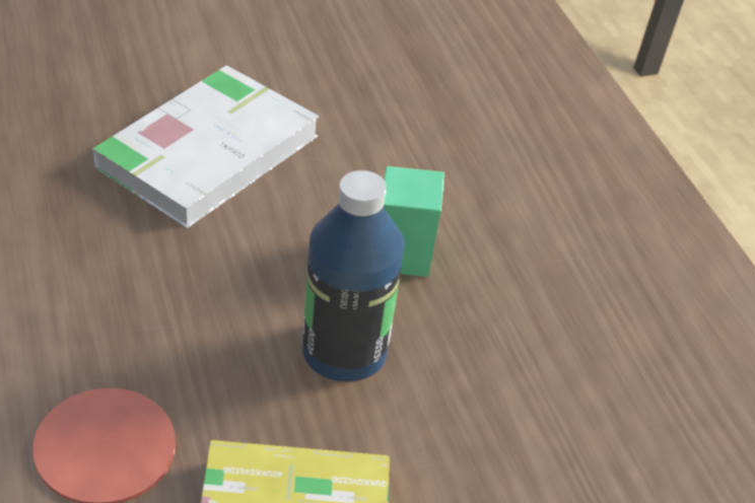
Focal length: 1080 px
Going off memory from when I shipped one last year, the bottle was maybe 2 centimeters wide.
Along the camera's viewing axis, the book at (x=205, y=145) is 95 centimeters out.
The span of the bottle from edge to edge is 6 centimeters.
